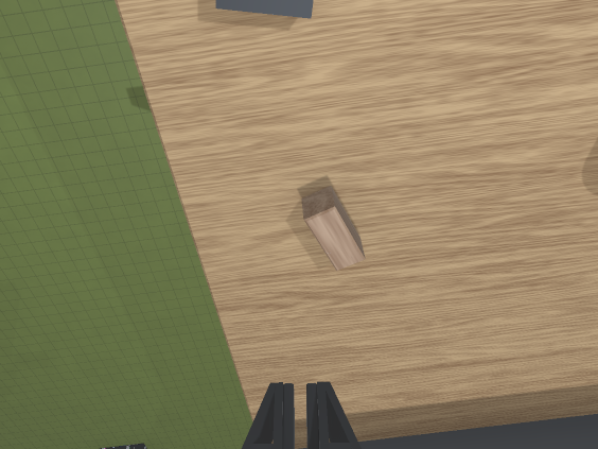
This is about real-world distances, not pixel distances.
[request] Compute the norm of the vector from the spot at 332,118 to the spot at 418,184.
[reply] 8.9 centimetres.
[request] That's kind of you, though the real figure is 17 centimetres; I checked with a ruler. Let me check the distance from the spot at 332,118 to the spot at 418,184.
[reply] 17 centimetres.
